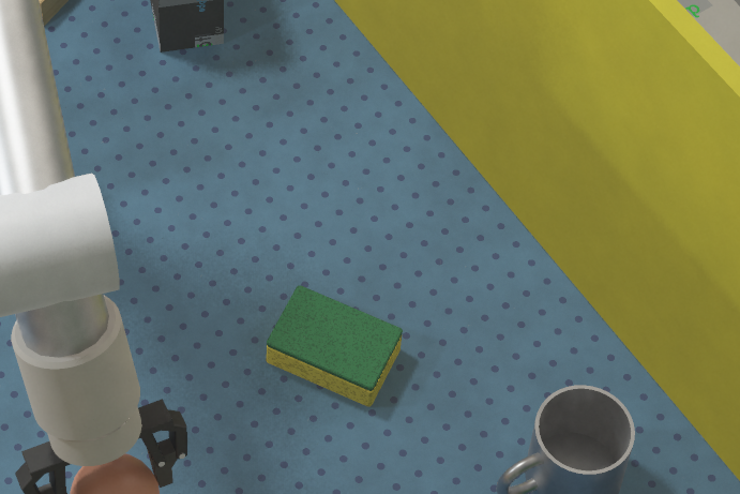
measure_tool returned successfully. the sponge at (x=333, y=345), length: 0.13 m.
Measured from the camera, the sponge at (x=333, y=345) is 2.7 m away.
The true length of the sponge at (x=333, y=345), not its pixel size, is 0.13 m.
